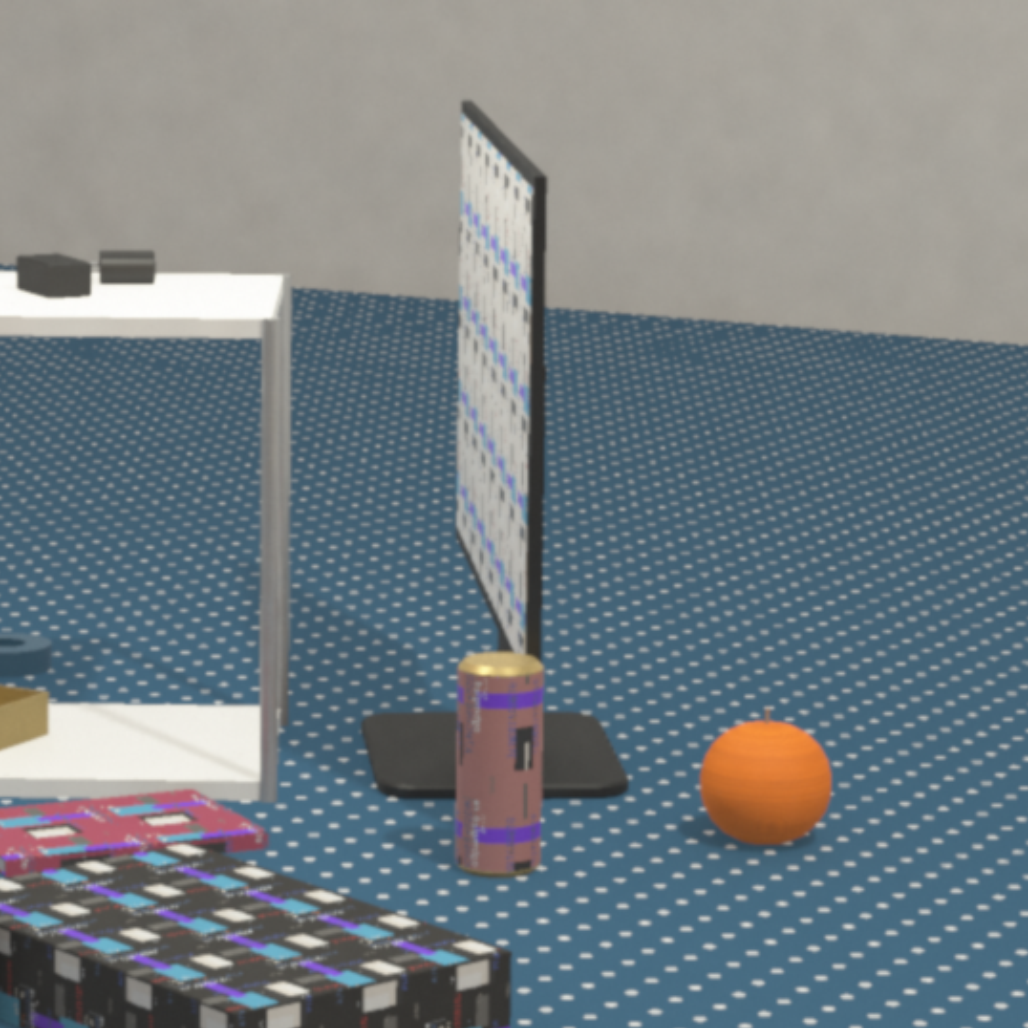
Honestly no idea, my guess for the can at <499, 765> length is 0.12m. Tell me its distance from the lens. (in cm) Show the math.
Physical size ≈ 14.0 cm
Endpoints: (497, 878), (500, 652)
Size in pixels = √((500 − 497)² + (878 − 652)²) = 226 px
Focal length ≈ 4380 px
Distance from the camera = focal length × physical size / size in pixels = 4380 × 14.0 / 226 = 271.3 cm
